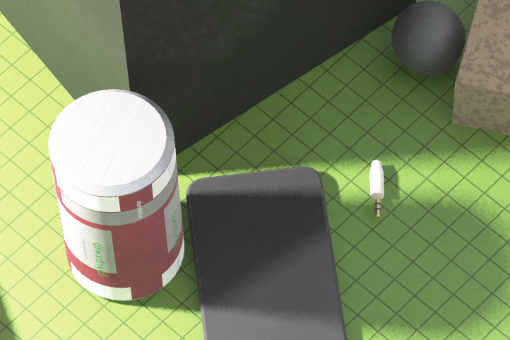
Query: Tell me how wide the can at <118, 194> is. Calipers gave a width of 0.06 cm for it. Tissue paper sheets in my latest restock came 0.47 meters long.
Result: I think there's been a mix-up: it looks like 0.06 meters, not 0.06 cm.
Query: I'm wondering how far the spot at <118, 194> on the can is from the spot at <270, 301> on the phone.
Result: About 0.13 meters.
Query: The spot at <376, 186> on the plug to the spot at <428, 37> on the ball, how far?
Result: About 0.09 meters.
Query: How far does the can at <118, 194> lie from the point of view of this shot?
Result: About 1.4 meters.
